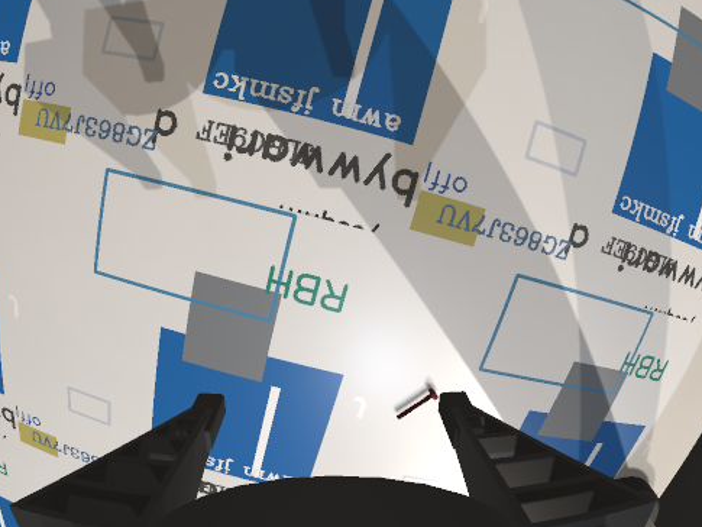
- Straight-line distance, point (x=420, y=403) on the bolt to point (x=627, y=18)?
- Estimated: 24.8 centimeters.
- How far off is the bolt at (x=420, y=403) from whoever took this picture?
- The depth is 25.6 centimeters.
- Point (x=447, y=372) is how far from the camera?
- 25.7 centimeters.
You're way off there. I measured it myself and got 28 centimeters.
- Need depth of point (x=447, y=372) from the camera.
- I'll go with the given 28 centimeters.
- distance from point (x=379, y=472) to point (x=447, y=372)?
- It comes to 9.1 centimeters.
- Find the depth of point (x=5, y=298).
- 26 centimeters.
